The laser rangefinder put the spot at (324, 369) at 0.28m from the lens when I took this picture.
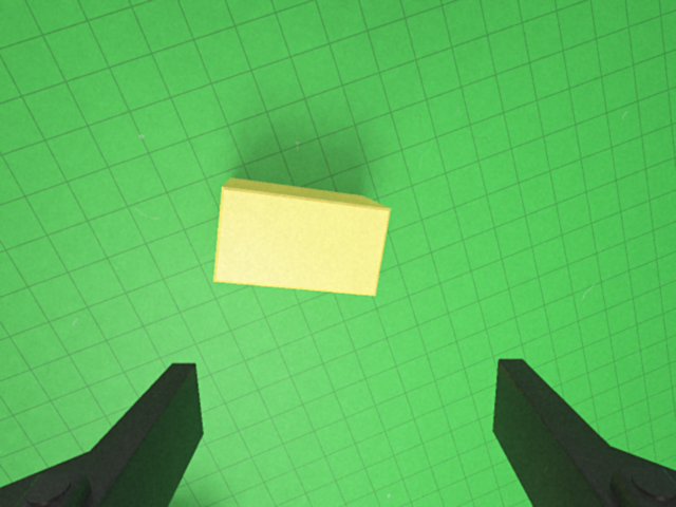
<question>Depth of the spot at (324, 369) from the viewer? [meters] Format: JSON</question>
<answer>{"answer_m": 0.28}</answer>
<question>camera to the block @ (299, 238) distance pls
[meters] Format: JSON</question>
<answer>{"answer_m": 0.196}</answer>
